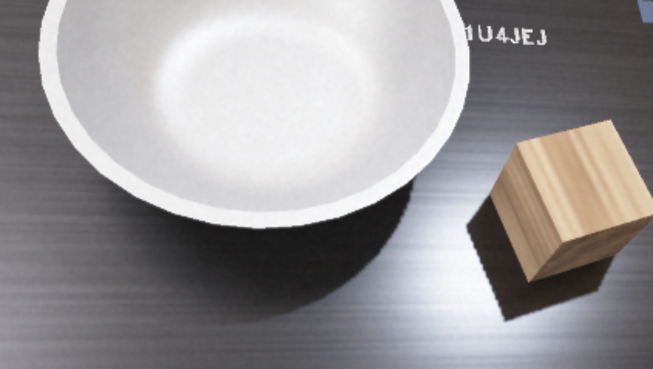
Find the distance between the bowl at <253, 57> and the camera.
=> Around 18.2 cm
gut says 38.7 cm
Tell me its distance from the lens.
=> Around 18.2 cm
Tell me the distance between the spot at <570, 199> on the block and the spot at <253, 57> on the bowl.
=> Around 8.2 cm
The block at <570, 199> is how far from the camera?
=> Around 14.7 cm
